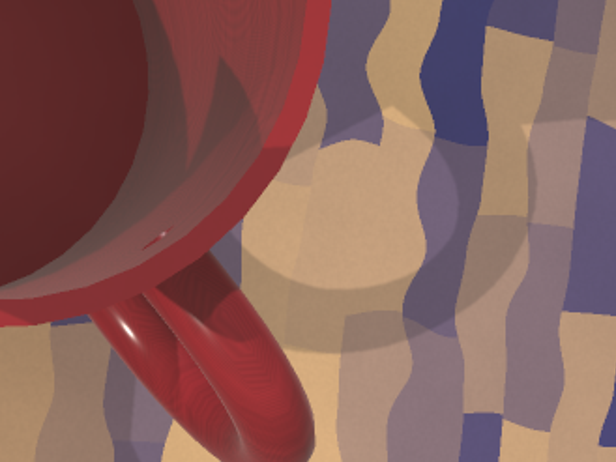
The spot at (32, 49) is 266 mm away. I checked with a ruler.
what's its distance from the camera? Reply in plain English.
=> That's given as 266 mm.
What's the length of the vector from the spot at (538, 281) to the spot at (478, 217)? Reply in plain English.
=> Straight line: 17 mm.
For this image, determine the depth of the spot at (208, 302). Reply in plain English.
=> The depth is 195 mm.
